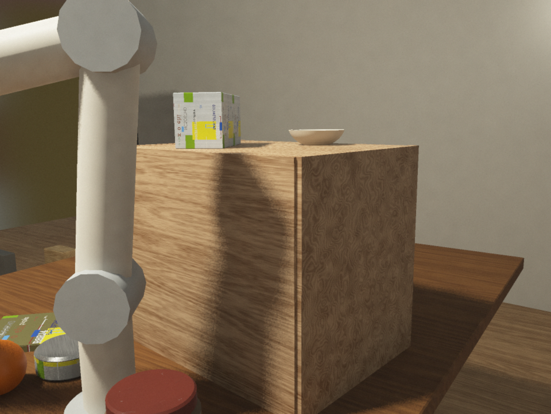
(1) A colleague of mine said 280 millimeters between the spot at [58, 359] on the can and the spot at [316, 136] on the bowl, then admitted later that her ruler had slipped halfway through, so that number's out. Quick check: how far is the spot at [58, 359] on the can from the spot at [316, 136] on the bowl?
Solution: Approx. 463 millimeters
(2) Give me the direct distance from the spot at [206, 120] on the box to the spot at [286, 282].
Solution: Approx. 256 millimeters
